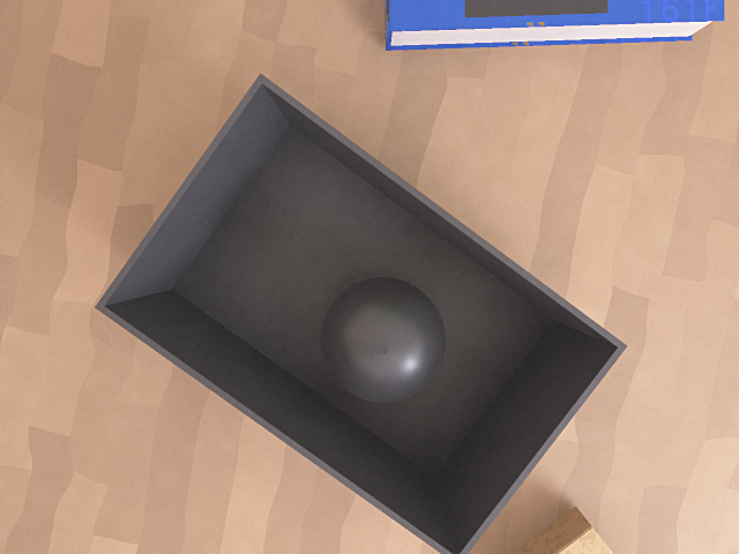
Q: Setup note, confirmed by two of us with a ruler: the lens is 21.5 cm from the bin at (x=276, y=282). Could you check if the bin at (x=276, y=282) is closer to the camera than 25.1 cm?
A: yes
